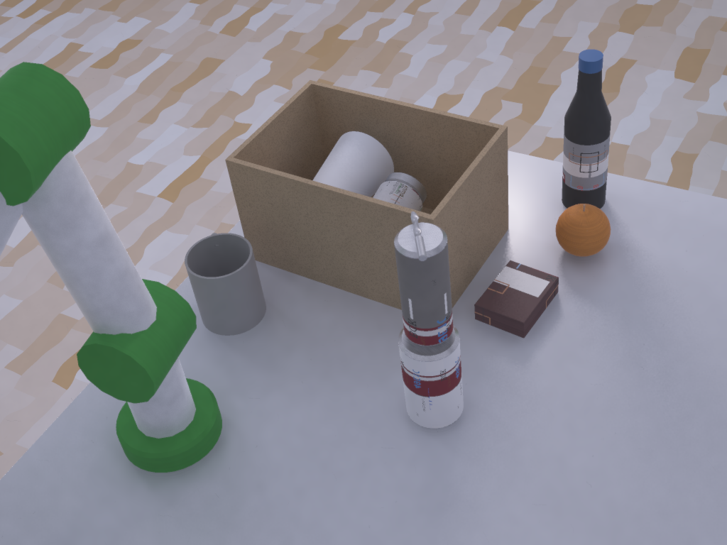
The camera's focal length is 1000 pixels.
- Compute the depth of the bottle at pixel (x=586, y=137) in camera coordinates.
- Approximately 51.2 in
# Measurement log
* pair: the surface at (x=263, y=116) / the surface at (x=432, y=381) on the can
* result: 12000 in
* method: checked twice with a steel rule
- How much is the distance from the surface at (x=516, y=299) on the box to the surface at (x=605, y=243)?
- Approximately 6.1 in
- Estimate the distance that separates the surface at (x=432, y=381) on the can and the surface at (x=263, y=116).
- 12000 in can't be right. It looks like about 79.1 in.
